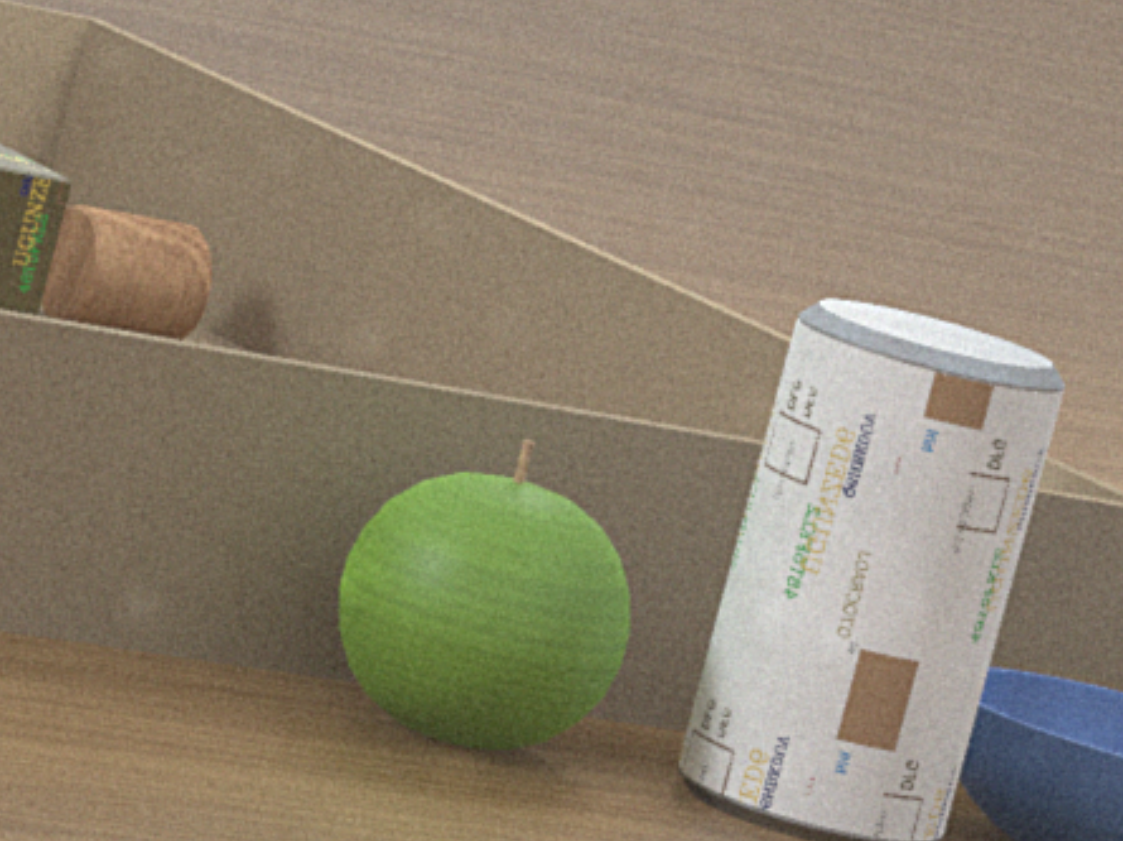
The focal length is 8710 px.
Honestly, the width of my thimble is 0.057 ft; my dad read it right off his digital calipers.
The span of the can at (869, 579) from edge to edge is 0.2 ft.
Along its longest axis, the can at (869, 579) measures 0.4 ft.
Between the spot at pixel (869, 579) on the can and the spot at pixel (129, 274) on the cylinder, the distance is 1.8 ft.
